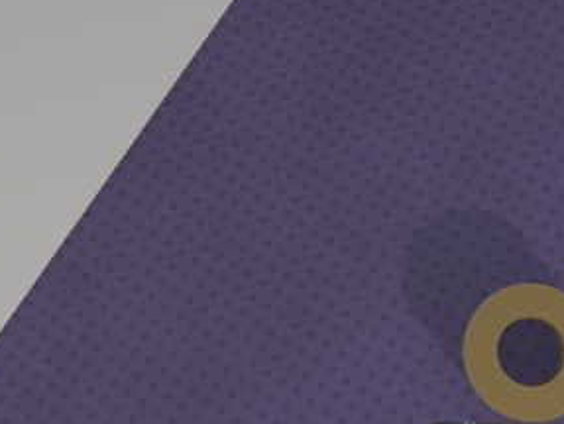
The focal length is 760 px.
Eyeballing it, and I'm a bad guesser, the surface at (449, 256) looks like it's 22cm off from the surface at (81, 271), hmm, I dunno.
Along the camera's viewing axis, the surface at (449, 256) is 37.6cm out.
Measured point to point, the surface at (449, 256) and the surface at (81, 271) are 19.1cm apart.
